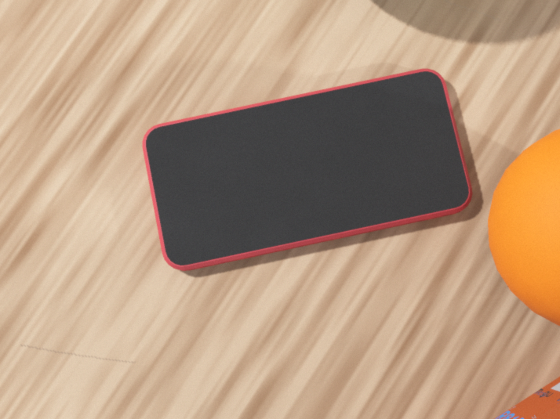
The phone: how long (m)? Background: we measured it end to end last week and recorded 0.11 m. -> 0.11
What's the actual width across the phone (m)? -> 0.05
